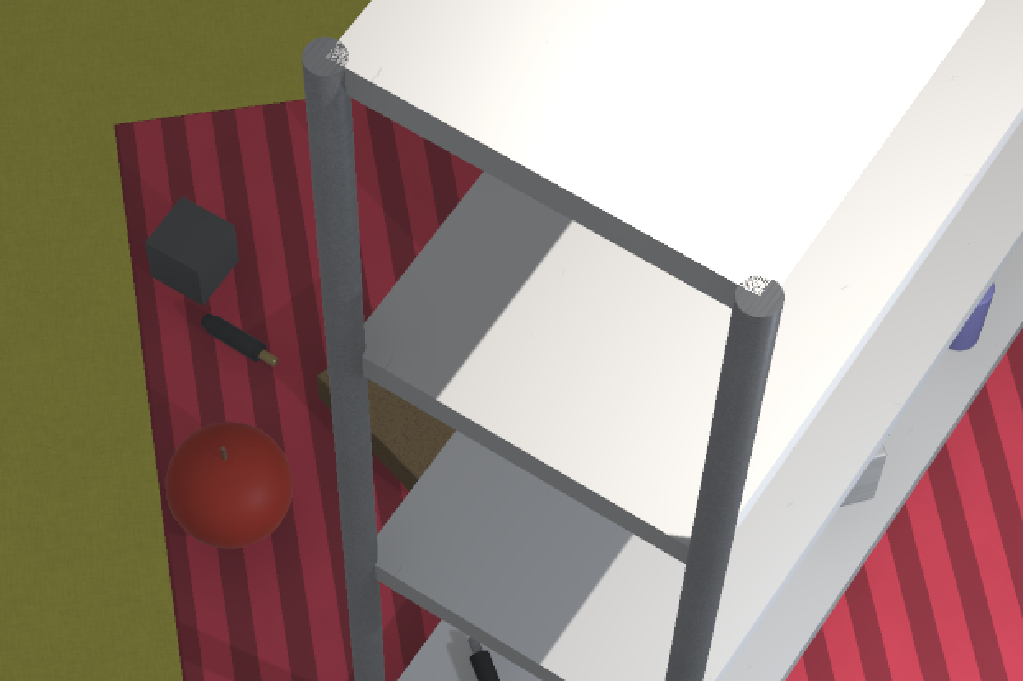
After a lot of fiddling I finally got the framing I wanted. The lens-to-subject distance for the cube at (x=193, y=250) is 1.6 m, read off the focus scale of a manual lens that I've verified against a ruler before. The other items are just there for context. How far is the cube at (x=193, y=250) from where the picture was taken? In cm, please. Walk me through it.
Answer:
Depth ~ 160.0 cm (from the question)
There's nothing to calculate: the depth is 160.0 cm.
